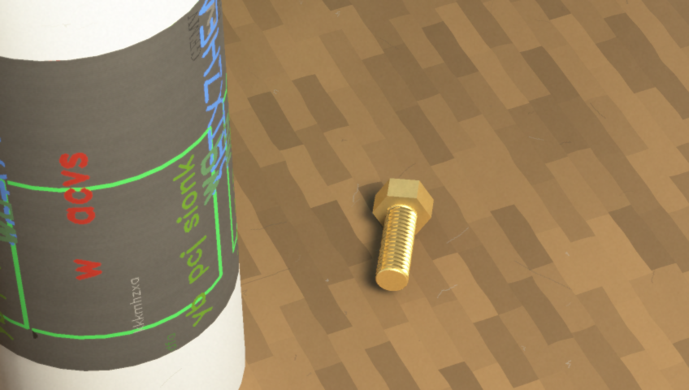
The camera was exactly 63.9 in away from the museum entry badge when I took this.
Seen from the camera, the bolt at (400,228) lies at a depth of 26.8 in.
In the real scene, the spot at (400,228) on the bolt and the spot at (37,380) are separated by 5 in, point to point.
